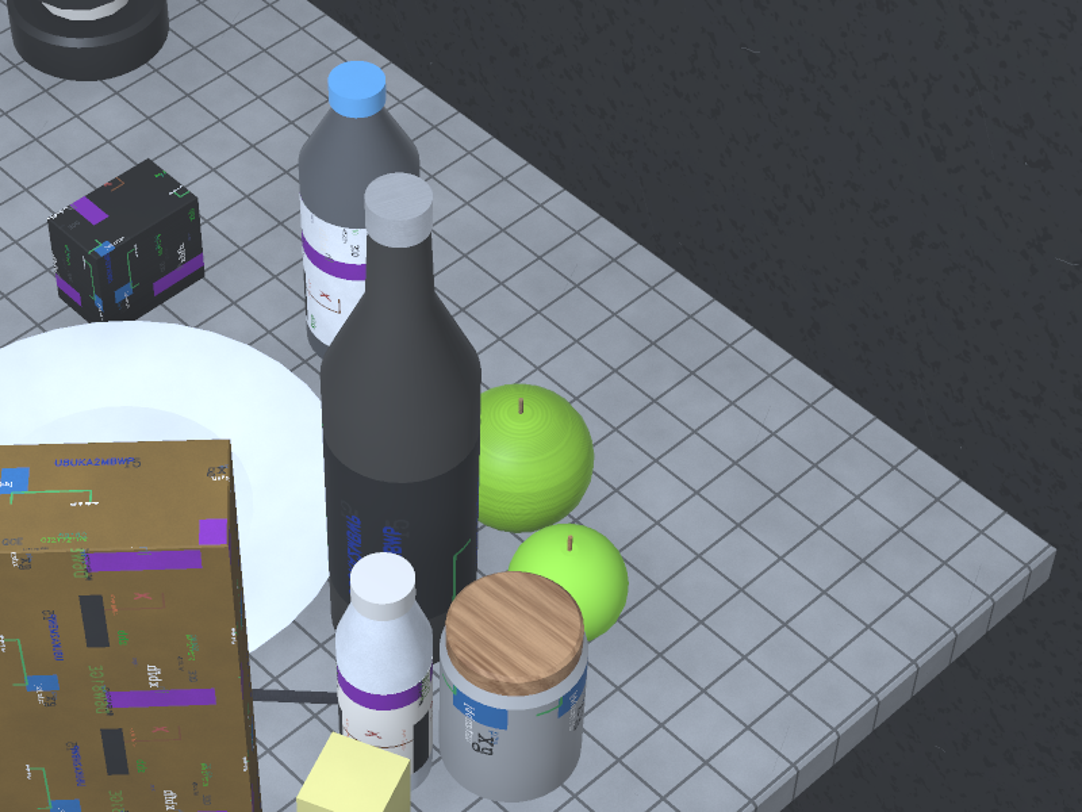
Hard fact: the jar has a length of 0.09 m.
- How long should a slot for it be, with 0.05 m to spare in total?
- 0.14 m.
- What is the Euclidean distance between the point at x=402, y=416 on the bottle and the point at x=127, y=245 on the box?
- 0.24 m.
